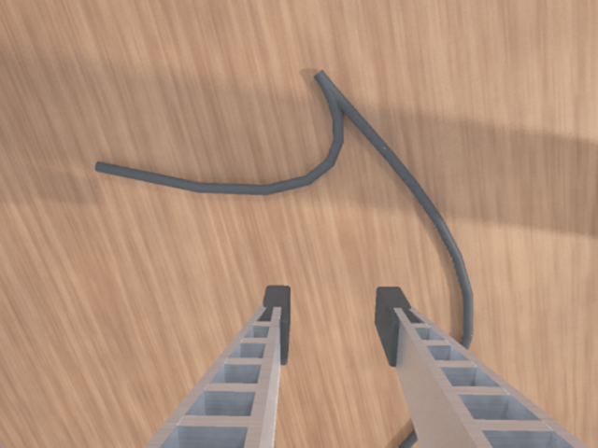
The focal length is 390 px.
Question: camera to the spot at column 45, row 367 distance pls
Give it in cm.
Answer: approximately 25.3cm

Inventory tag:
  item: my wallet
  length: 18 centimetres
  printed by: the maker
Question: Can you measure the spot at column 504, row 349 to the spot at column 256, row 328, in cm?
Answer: approximately 20cm

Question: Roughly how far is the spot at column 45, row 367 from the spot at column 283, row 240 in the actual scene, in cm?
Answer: approximately 18.2cm

